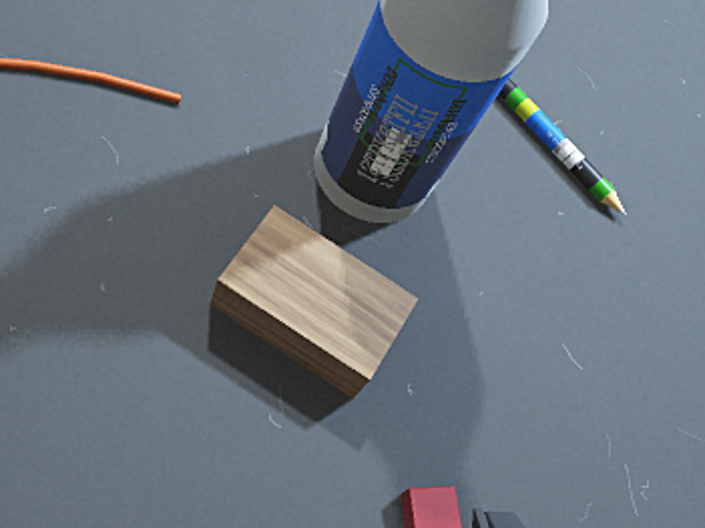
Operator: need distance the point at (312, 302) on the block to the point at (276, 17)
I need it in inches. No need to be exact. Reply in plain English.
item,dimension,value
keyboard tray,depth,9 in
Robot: It's about 7 in.
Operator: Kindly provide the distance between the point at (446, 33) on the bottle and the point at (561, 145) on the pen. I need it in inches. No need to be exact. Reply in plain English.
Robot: I'd say 7 in.
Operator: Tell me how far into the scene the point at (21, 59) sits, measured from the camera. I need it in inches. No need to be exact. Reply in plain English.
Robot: Depth: 17 in.
